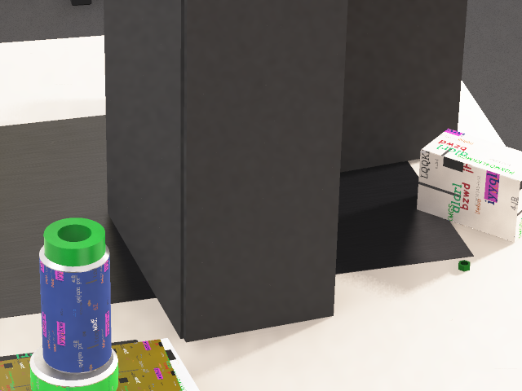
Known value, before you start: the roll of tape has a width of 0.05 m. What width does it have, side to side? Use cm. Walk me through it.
True span ≈ 5.0 cm (given)
There's nothing to calculate: the width is 5.0 cm.
